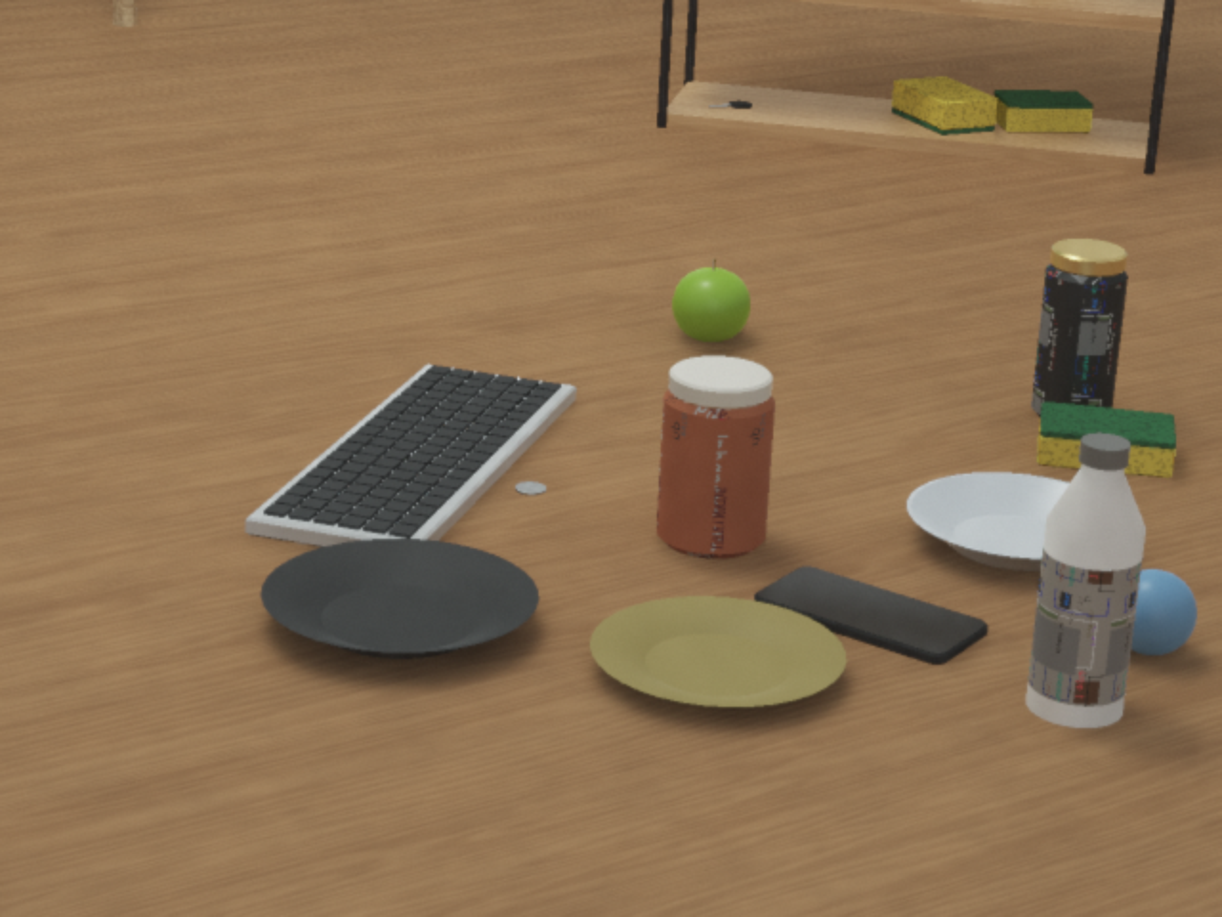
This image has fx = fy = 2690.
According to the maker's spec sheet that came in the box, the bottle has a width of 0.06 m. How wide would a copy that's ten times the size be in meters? 0.6 m
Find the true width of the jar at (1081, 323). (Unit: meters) 0.06 m
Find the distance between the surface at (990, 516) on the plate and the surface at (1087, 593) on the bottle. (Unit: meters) 0.35 m
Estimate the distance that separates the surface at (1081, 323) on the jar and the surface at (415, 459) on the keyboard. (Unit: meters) 0.56 m
